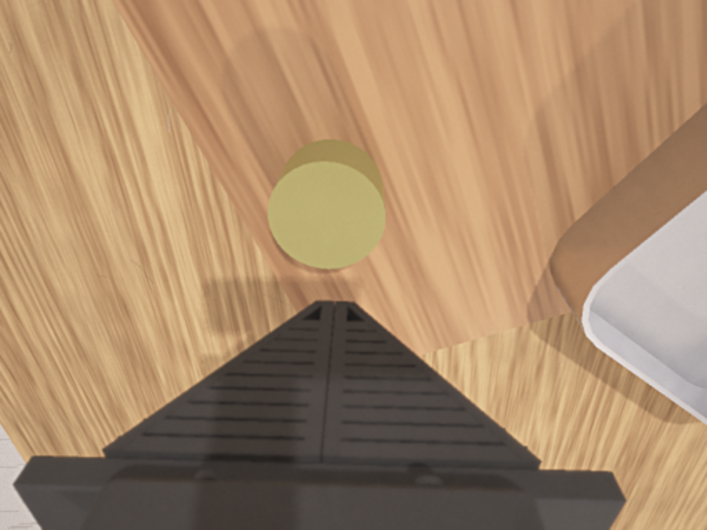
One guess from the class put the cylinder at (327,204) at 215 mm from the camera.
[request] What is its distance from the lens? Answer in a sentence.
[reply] The camera is separated from the cylinder at (327,204) by 175 mm.
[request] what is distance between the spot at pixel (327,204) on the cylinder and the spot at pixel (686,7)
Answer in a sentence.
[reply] Measured in 3D, the distance from the spot at pixel (327,204) on the cylinder to the spot at pixel (686,7) is 144 mm.
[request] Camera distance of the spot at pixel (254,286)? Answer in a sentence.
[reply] Relative to the camera, the spot at pixel (254,286) sits at a depth of 230 mm.
